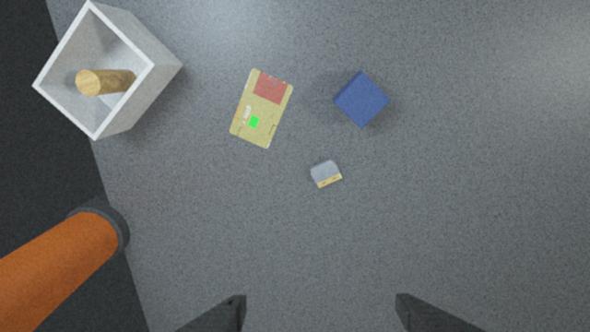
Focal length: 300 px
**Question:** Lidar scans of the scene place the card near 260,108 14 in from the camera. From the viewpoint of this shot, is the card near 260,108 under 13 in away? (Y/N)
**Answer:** N

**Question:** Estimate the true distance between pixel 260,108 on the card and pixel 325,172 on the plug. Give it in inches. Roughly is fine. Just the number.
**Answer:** 4

